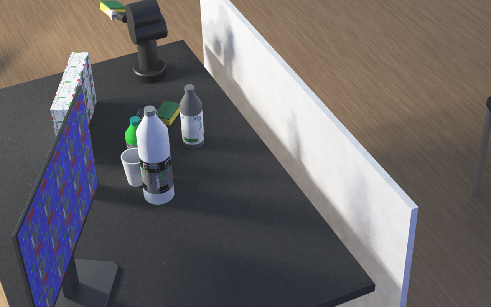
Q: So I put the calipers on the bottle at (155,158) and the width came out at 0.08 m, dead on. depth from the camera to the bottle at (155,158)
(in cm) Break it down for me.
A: Real size ≈ 8.0 cm (your figure)
Opposite edges: (139, 156), (170, 153)
Apparent size = √((170 − 139)² + (156 − 153)²) = 31 px
Focal length ≈ 930 px
Depth = focal length × real size ÷ apparent size = 930 × 8.0 ÷ 31 = 240.0 cm
